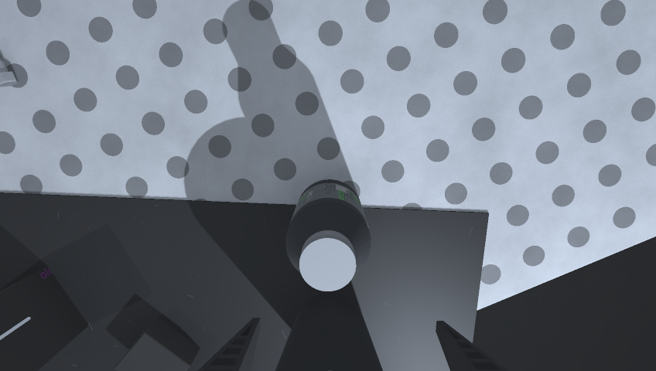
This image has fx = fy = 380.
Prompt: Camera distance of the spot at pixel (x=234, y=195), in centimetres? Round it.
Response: 31

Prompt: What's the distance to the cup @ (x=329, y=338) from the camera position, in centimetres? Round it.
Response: 24

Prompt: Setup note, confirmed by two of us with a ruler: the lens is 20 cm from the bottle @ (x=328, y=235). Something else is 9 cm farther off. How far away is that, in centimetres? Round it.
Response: 29

